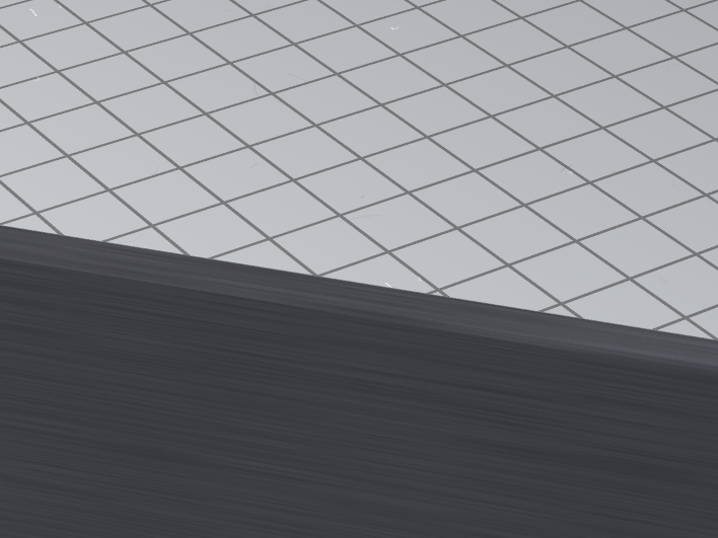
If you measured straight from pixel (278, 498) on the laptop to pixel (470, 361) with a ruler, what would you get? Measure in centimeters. 6.7
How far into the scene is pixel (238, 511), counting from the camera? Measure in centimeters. 59.2
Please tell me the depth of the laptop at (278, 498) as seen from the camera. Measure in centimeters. 58.6
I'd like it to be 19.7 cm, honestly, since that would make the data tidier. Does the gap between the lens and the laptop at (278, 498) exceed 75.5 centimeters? no
